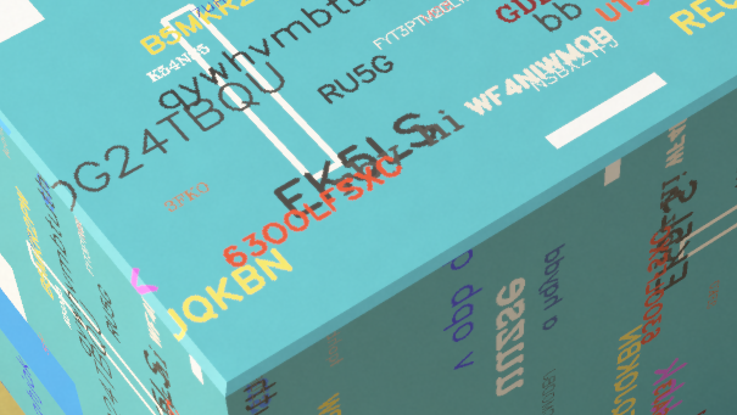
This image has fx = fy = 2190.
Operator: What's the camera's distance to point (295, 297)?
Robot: About 20.4 centimeters from the camera.
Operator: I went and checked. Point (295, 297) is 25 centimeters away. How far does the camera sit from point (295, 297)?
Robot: 25 centimeters.
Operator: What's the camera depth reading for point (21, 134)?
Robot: 26.8 centimeters.
